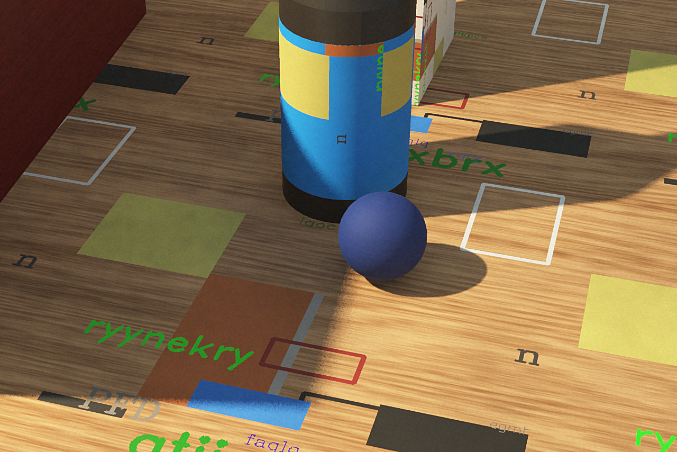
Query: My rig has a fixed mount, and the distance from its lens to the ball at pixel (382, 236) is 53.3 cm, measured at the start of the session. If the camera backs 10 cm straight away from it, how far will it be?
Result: 63.3 cm
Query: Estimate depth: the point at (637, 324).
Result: About 53.6 cm
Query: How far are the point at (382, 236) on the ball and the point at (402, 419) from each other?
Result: About 8.8 cm
